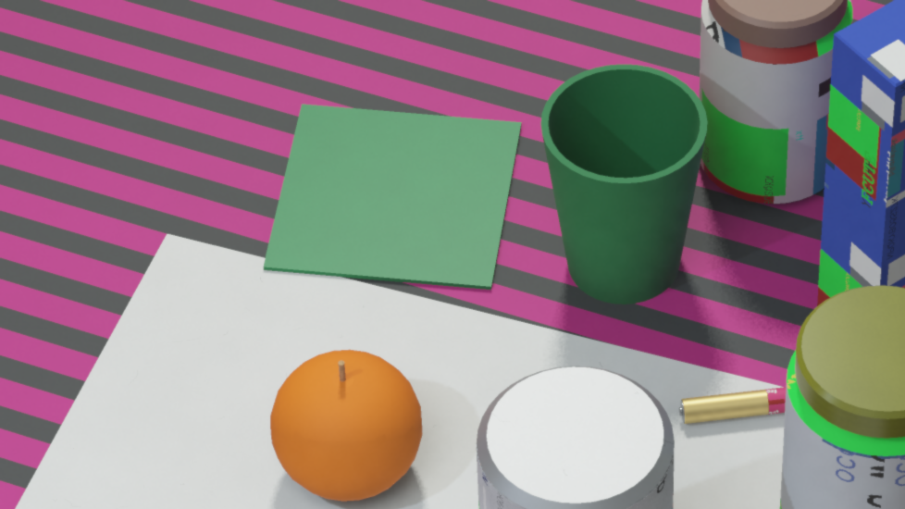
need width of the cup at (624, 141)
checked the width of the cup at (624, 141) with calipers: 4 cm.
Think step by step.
Real size = 4.0 cm (from the question)
So the width is 4.0 cm.
